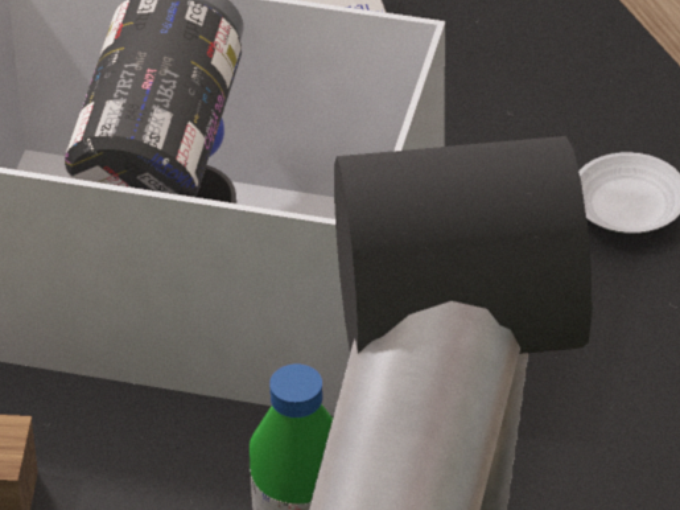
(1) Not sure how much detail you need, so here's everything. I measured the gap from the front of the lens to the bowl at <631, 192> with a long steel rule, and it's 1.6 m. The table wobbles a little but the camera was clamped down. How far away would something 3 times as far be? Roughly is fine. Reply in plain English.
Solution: That would be 4.8 m.
